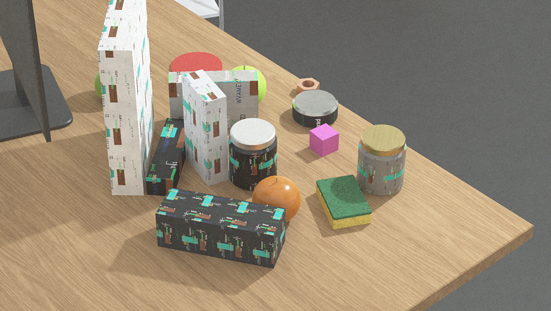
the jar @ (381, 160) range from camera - 2m.
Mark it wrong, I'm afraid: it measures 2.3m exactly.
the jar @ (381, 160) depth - 2.3m.
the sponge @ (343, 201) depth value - 2.3m.
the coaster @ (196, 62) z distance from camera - 2.7m.
